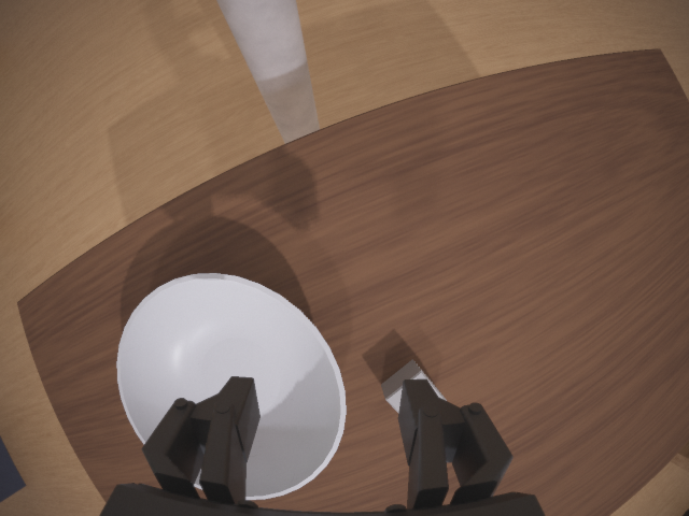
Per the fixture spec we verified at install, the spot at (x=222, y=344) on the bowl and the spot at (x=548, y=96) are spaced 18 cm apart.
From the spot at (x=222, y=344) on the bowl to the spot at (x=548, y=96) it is 18 cm.
